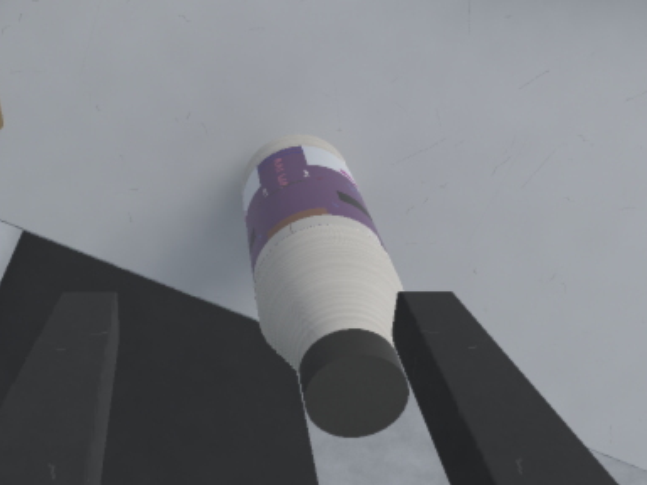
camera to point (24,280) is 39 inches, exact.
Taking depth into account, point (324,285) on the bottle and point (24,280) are 32.8 inches apart.
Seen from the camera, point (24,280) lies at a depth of 39 inches.
